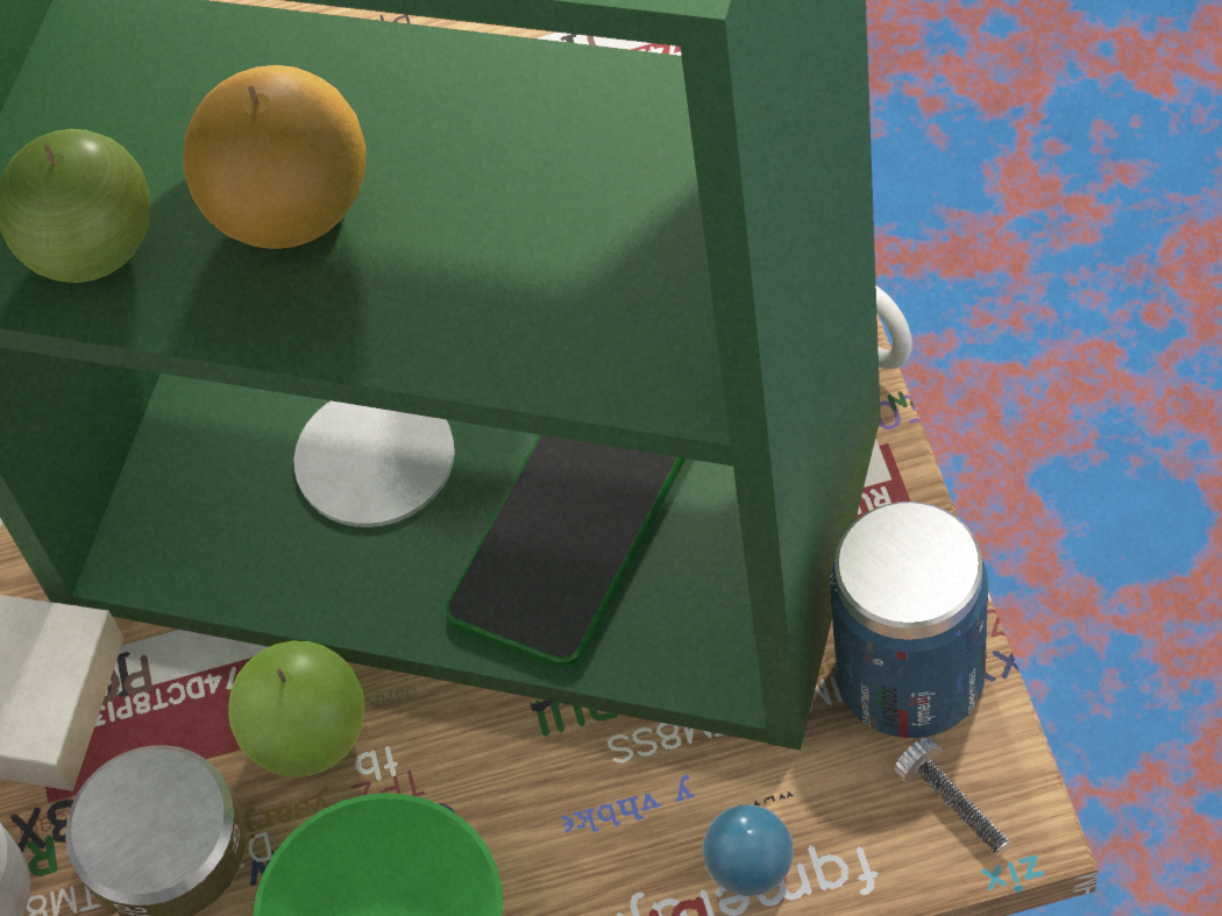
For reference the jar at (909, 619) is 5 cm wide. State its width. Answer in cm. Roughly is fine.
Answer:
5 cm
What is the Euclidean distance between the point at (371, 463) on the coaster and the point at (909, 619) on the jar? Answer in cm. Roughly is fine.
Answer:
24 cm
